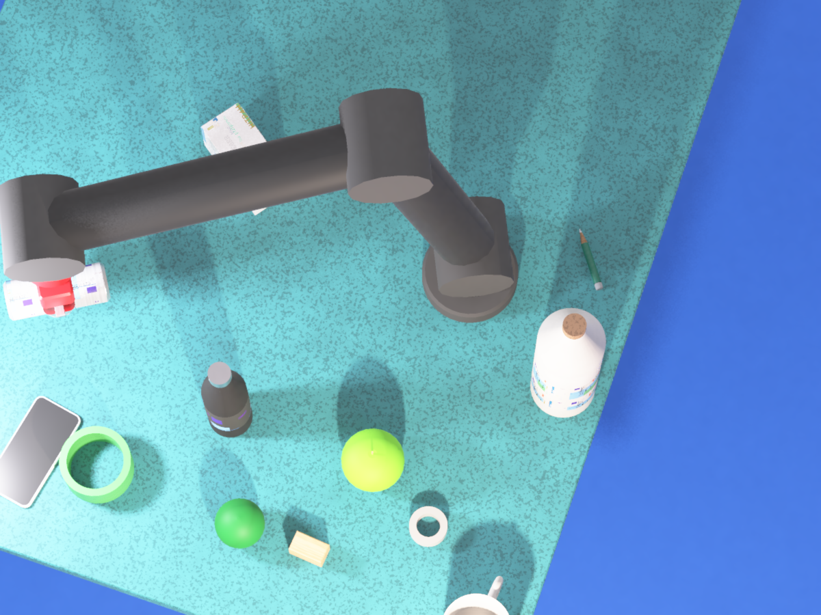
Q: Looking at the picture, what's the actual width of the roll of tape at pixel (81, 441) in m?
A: 0.09 m, roughly.
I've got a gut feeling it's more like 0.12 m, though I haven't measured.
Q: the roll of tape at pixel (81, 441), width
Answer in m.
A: The roll of tape at pixel (81, 441): about 0.09 m.
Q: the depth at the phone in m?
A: It's roughly 3.92 m from the lens.
